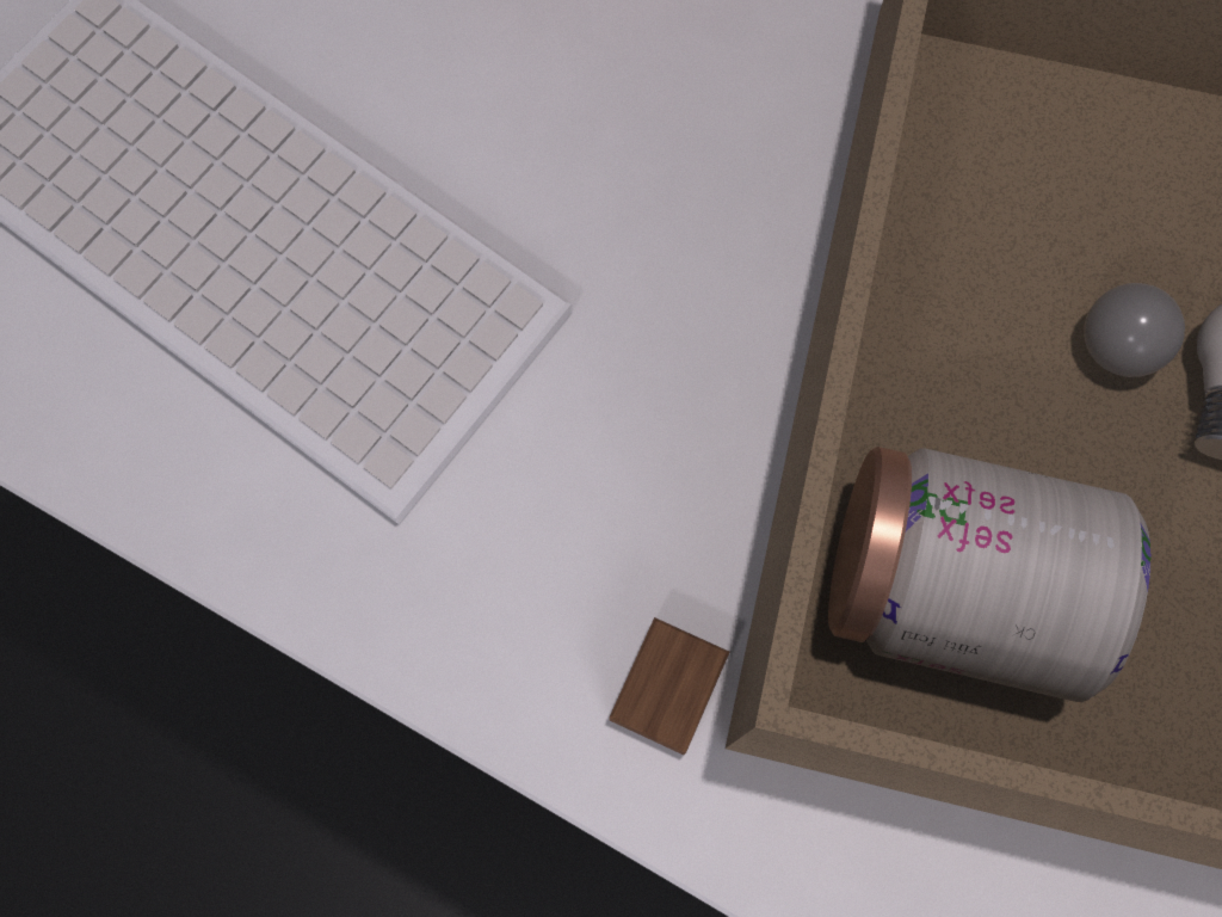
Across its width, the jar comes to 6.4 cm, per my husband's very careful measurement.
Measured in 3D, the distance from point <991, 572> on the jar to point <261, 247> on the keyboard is 27.2 cm.
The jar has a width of 6.4 cm.
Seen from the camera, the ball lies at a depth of 43.9 cm.
